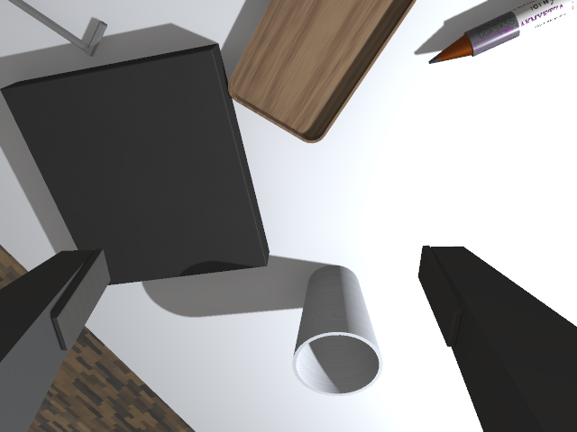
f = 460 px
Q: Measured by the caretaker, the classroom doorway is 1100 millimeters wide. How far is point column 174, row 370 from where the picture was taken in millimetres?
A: 525 millimeters.
